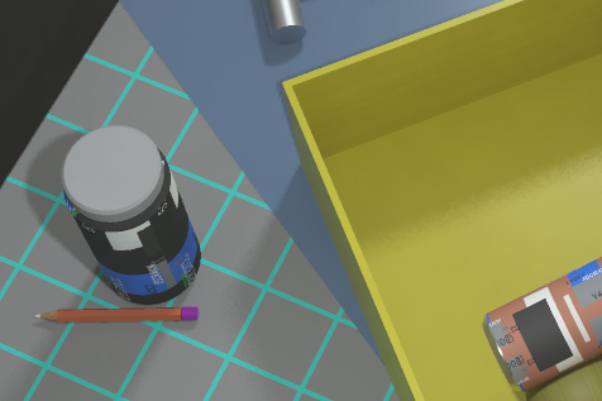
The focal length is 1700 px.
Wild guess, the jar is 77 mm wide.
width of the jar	64 mm
